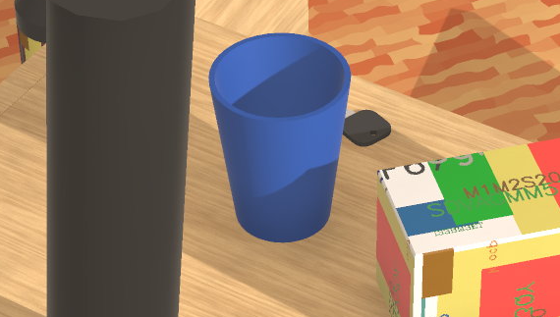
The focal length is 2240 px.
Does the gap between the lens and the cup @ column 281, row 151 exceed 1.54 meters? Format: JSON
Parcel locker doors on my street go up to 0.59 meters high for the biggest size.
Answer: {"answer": false}
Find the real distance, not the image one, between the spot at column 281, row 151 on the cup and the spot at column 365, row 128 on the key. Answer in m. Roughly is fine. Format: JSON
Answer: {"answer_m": 0.12}
